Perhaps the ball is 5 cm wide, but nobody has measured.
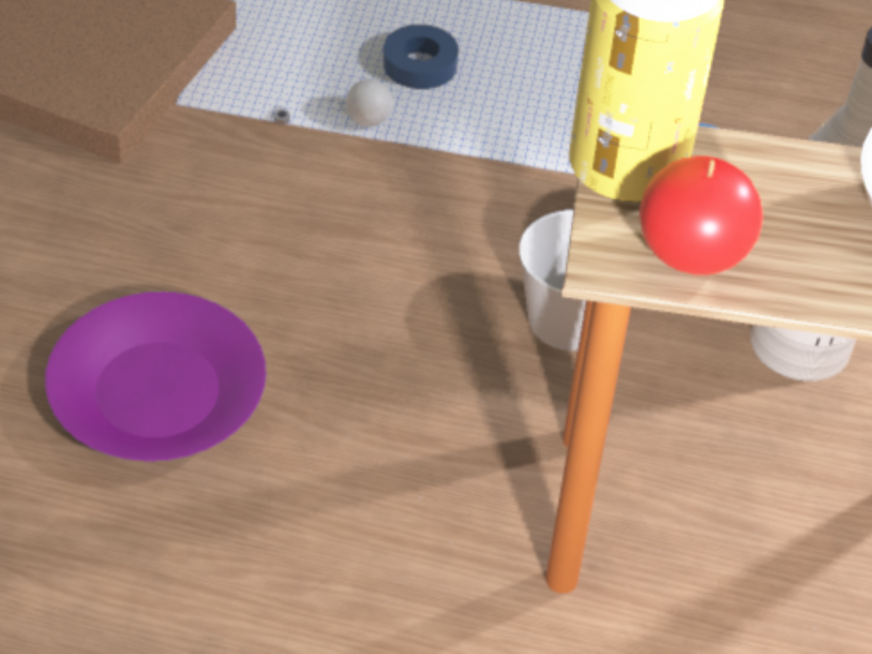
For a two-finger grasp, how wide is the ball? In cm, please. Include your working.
Depth ≈ 157.9 cm
Edges: (346, 103), (391, 103)
Span in the image = 391 − 346 = 45 px
Focal length ≈ 1890 px
Actual span = depth × span in the image ÷ focal length = 157.9 × 45 ÷ 1890 = 3.8 cm
